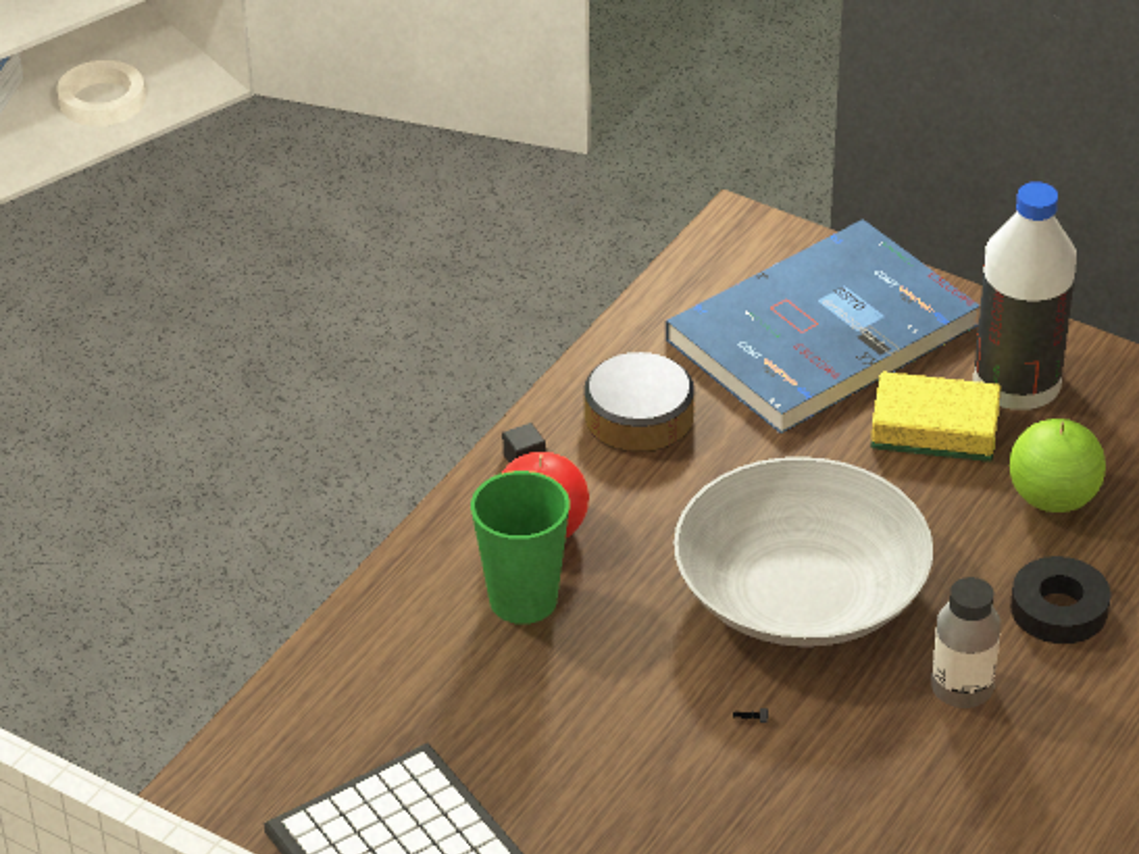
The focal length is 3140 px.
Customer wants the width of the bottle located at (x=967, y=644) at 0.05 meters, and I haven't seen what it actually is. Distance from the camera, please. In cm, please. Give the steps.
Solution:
Actual size ≈ 4.3 cm
Opposite edges: (935, 639), (997, 646)
Apparent size = sqrt((997 - 935)^2 + (646 - 639)^2) = 62 px
Distance from the camera = focal length * actual size / apparent size = 3140 * 4.3 / 62 = 217.8 cm
